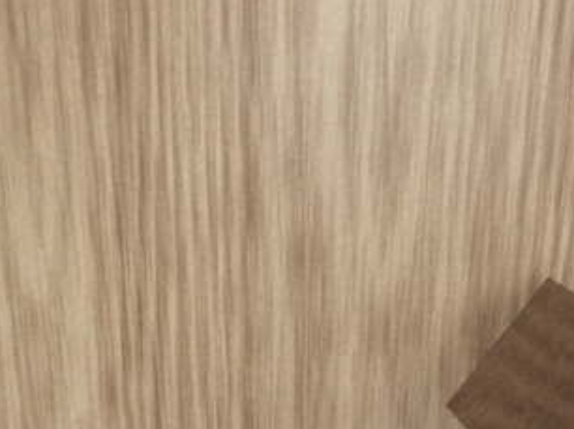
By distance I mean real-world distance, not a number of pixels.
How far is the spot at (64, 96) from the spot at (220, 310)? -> About 41 mm.
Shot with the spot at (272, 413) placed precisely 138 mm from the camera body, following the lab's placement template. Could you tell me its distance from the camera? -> 138 mm.
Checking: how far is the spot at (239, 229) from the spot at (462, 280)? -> About 40 mm.
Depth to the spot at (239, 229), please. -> About 128 mm.
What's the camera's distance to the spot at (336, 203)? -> About 131 mm.
